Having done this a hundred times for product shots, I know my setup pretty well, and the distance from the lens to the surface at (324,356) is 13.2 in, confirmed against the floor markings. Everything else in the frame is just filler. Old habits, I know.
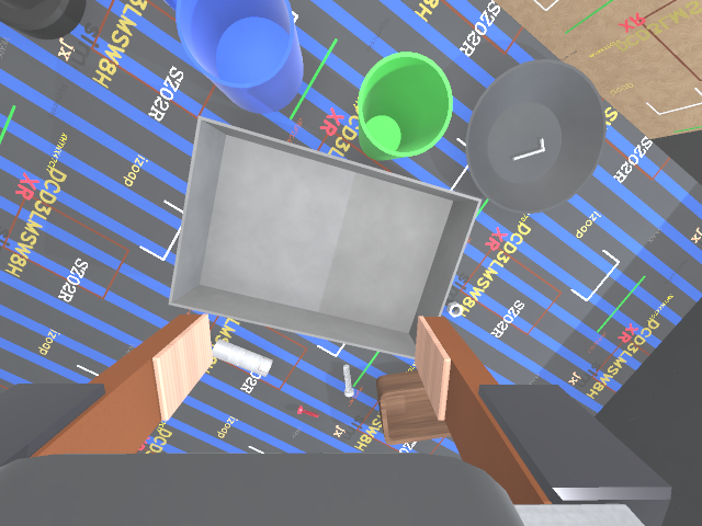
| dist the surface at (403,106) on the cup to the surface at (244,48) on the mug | 5.9 in |
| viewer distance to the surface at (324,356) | 13.2 in |
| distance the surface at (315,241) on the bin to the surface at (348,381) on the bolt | 6.4 in |
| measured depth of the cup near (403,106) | 9.9 in |
